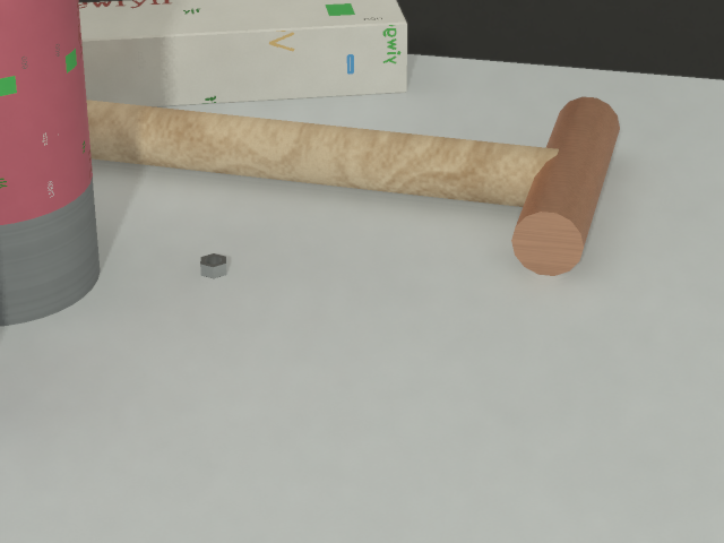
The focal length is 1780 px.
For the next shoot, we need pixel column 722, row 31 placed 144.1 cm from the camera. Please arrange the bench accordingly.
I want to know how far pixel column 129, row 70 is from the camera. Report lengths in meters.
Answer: 0.792 meters.
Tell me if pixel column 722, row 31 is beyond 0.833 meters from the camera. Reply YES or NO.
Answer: YES.
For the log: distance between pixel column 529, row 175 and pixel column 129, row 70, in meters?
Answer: 0.201 meters.
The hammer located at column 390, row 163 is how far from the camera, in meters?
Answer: 0.709 meters.
